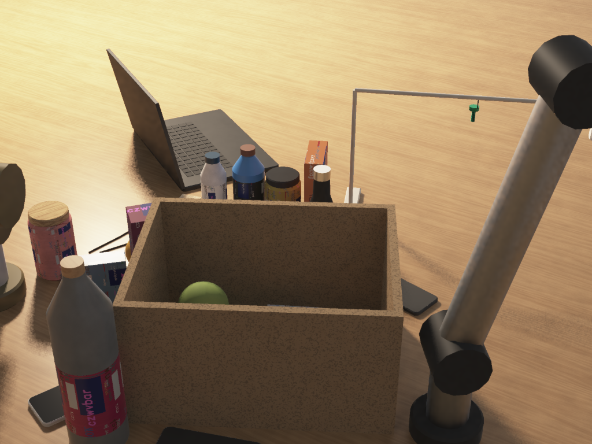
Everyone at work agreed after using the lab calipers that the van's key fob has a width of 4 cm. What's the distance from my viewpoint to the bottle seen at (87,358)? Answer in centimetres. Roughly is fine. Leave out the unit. 117
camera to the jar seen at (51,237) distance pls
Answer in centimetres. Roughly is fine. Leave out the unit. 158
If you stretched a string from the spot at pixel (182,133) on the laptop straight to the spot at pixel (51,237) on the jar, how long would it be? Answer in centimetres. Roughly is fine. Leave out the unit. 63
